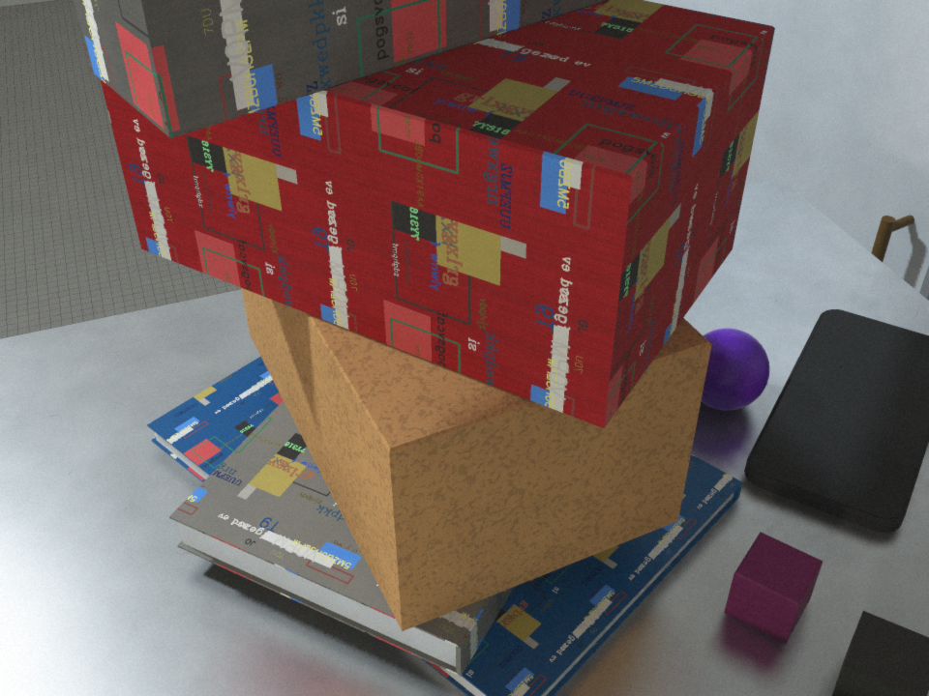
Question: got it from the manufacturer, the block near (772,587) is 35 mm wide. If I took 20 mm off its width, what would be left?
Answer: 15 mm

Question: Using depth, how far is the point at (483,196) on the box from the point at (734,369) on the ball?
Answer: roughly 279 mm

